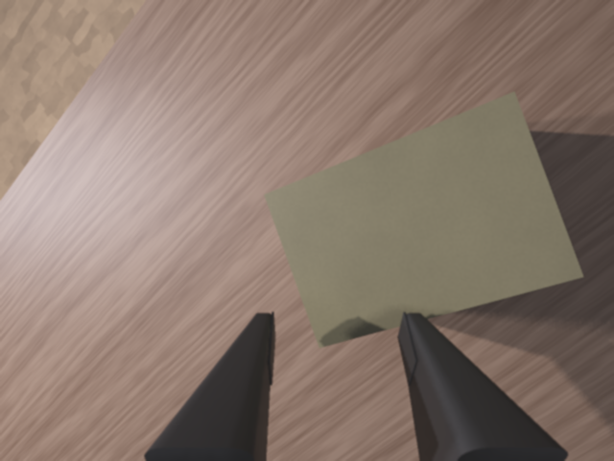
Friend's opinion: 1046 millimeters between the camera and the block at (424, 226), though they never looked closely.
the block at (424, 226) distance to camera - 118 millimeters.
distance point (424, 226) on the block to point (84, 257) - 198 millimeters.
